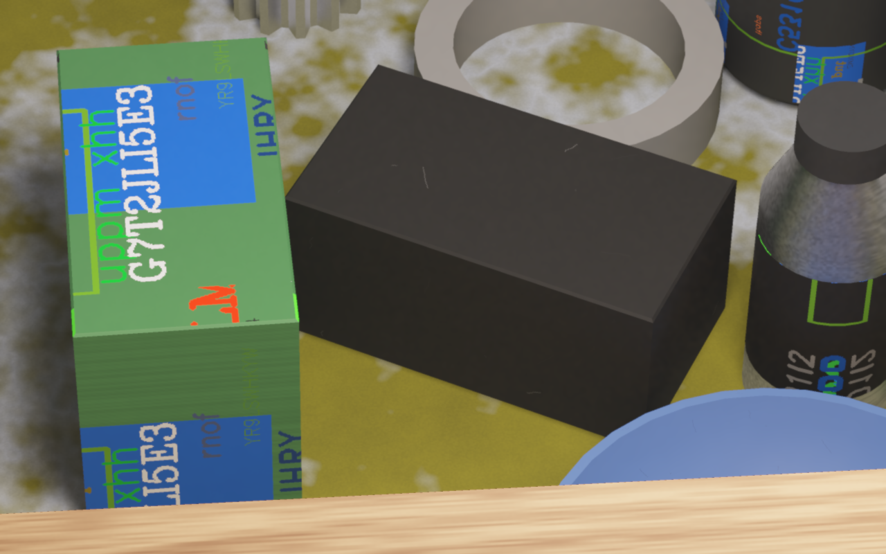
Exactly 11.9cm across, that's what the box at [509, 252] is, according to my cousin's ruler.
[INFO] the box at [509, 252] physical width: 11.9cm
